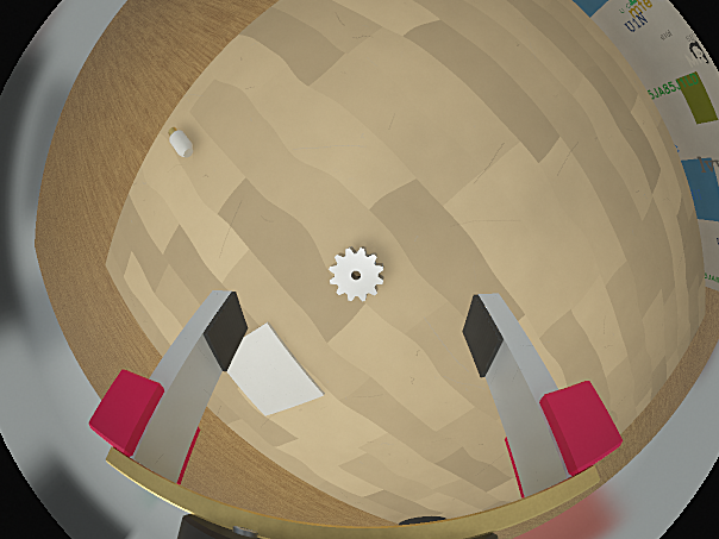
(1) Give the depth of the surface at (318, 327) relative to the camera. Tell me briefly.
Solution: Approximately 203 mm.
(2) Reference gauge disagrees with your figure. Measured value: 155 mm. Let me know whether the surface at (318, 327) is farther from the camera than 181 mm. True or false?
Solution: False.
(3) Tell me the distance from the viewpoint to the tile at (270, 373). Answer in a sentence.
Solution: That's 165 mm.
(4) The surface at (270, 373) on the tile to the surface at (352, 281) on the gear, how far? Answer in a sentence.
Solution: It comes to 97 mm.
